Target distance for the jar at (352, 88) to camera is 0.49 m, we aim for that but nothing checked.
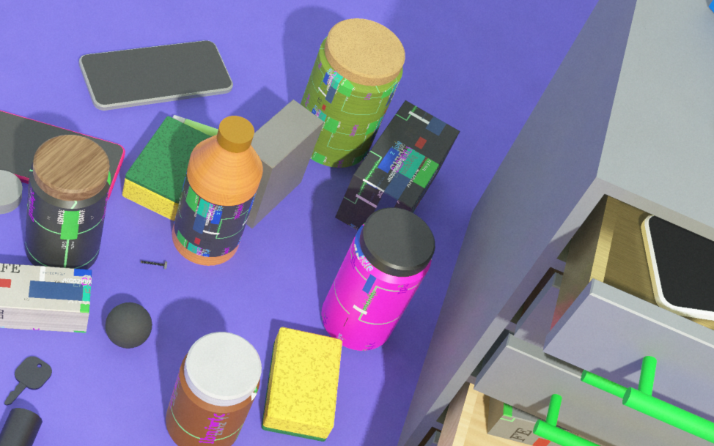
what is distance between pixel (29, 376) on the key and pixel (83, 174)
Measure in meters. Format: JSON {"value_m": 0.177}
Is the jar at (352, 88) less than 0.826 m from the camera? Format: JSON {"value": false}
